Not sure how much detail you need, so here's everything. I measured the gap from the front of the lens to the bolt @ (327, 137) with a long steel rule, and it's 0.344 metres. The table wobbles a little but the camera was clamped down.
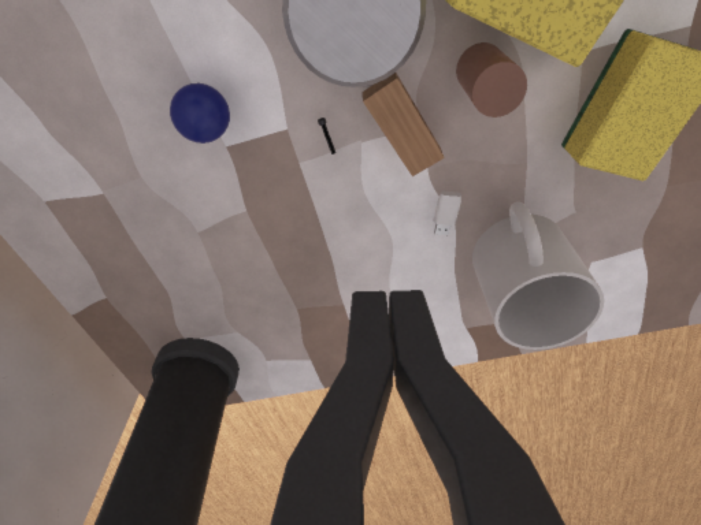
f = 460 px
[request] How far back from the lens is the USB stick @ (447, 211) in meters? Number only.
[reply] 0.379
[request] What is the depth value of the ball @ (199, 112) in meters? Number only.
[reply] 0.299
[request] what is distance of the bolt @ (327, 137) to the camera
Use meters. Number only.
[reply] 0.344
